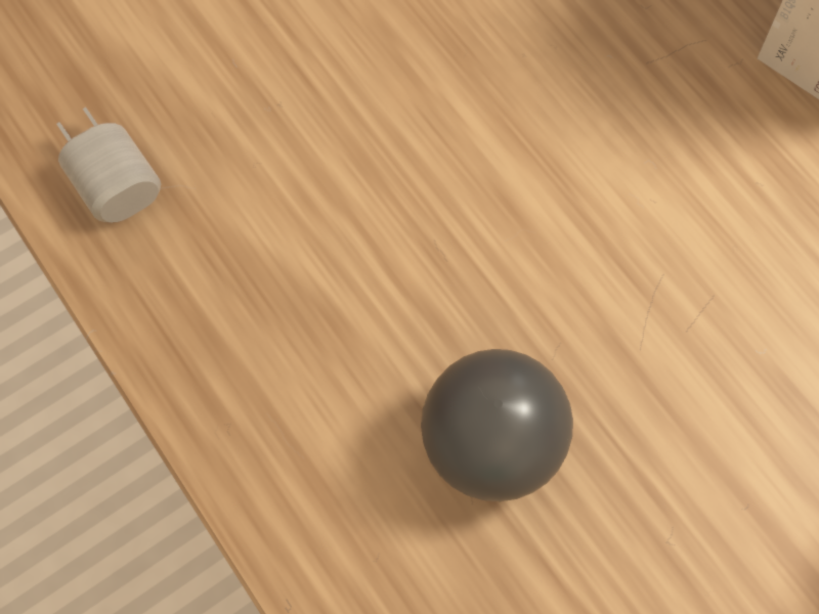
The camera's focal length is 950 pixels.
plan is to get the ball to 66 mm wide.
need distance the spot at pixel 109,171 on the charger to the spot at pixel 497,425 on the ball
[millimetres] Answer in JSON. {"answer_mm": 200}
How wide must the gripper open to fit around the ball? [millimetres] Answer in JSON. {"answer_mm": 55}
